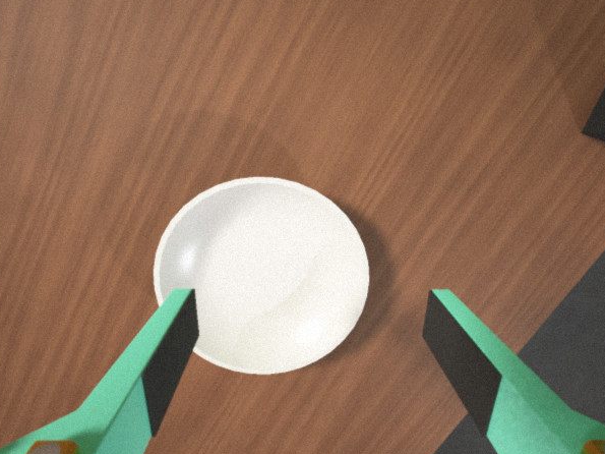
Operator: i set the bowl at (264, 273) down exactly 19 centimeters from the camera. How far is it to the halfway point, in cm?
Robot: 9.5
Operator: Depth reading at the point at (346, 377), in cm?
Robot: 22
